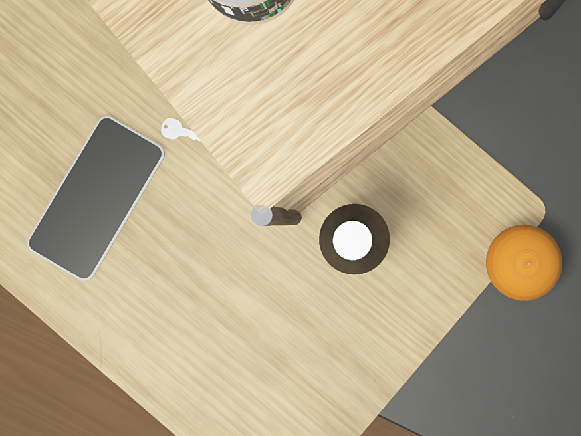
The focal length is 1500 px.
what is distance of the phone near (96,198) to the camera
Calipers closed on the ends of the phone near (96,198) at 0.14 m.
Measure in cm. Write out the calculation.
Real size ≈ 14.0 cm (as stated)
Edges: (56, 265), (135, 131)
Size in the image = √((135 - 56)² + (265 - 131)²) = 156 px
Depth = focal length · real size / size in the image = 1500 · 14.0 / 156 = 134.6 cm
